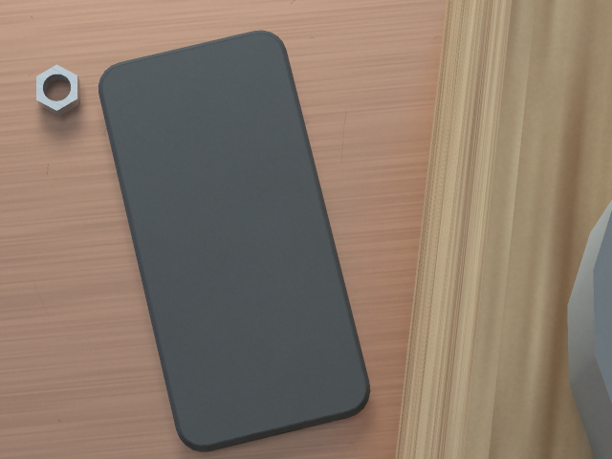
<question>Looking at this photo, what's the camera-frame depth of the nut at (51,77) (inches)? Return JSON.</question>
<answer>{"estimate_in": 31.5}</answer>
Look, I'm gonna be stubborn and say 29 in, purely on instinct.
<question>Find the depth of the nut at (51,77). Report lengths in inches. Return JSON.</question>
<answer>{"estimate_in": 31.5}</answer>
